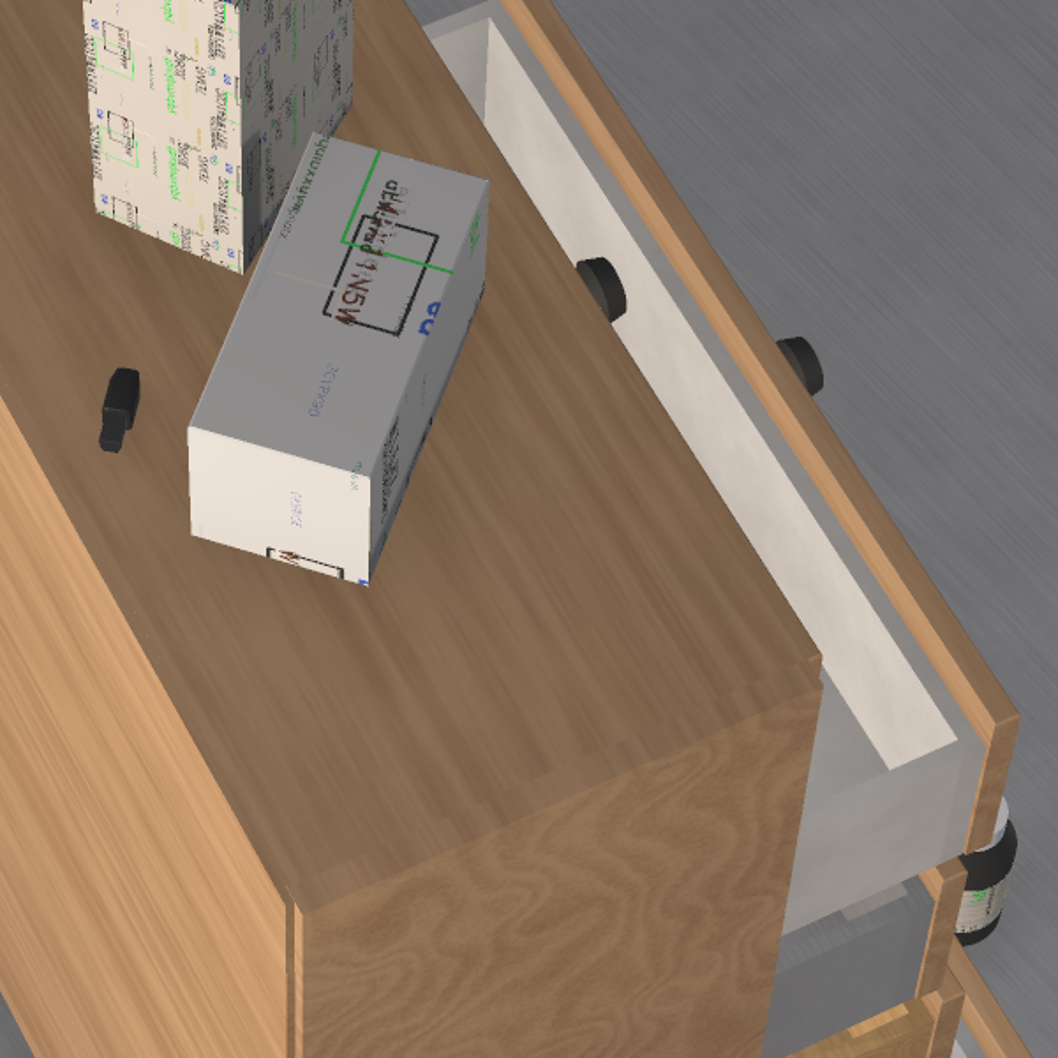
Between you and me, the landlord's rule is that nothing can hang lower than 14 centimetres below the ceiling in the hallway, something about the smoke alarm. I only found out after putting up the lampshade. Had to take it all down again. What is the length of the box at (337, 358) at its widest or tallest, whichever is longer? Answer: Approximately 15 centimetres.
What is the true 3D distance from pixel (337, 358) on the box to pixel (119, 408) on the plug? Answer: Straight line: 10 centimetres.
